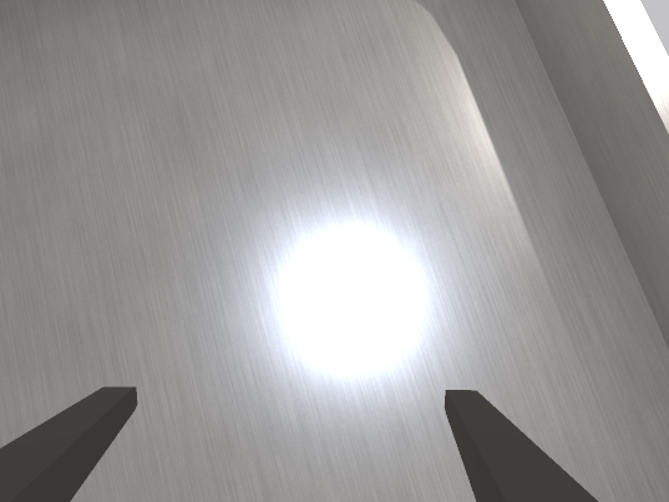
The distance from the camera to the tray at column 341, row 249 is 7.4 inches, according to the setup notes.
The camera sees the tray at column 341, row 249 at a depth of 7.4 inches.
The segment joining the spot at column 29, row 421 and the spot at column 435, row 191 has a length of 6.7 inches.
